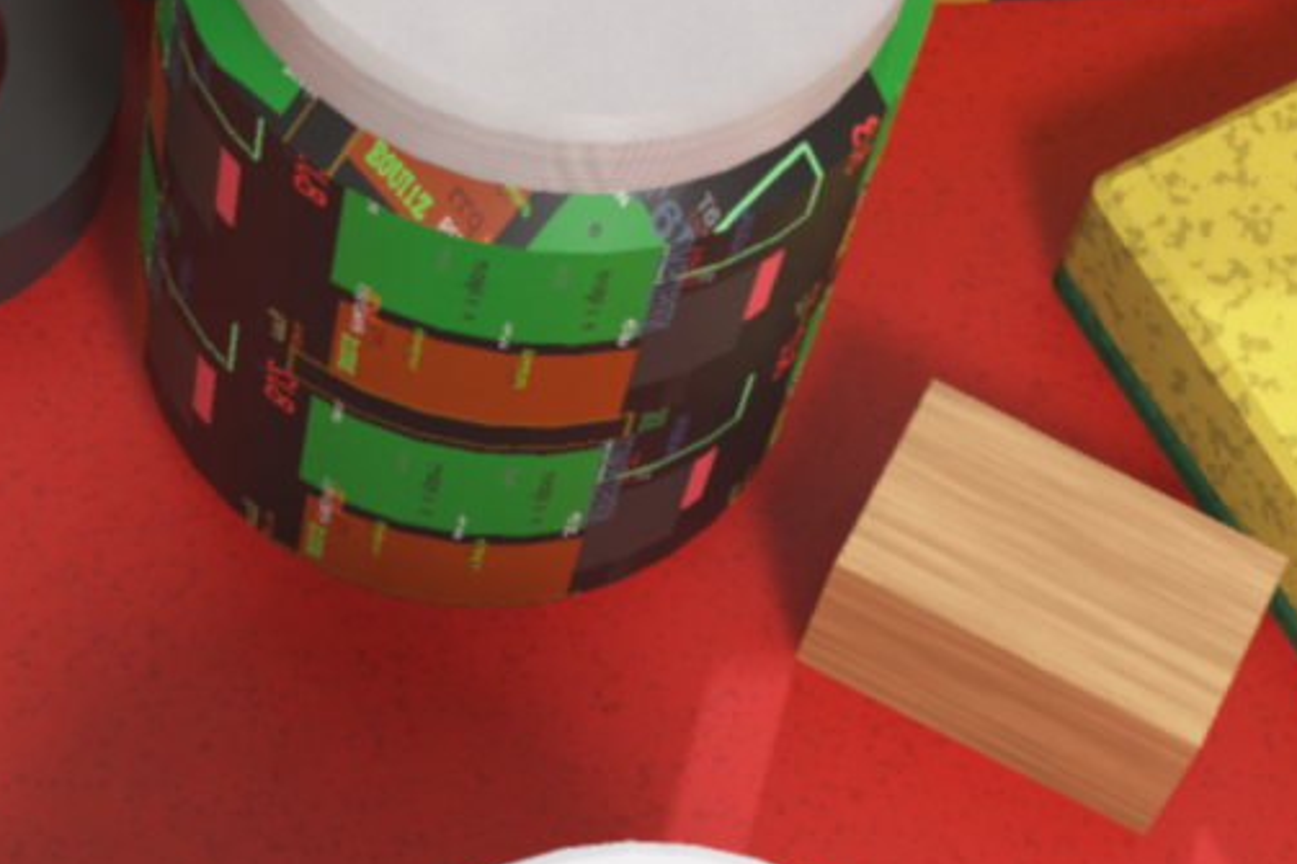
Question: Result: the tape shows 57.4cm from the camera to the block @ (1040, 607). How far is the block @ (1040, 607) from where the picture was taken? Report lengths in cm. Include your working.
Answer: Depth ≈ 57.4 cm (from the question)
No estimate is needed, so the answer is 57.4 cm.
